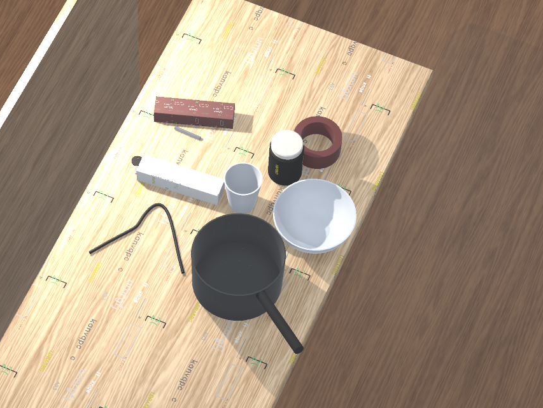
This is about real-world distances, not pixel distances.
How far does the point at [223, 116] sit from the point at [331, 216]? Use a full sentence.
Taking depth into account, the point at [331, 216] and the point at [223, 116] are 0.34m apart.
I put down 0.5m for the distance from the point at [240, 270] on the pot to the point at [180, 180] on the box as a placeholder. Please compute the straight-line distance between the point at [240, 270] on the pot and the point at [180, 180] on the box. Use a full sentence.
The distance from the point at [240, 270] on the pot to the point at [180, 180] on the box is 0.25m.
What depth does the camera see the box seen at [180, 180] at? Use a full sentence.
The camera depth at the box seen at [180, 180] is 4.71m.
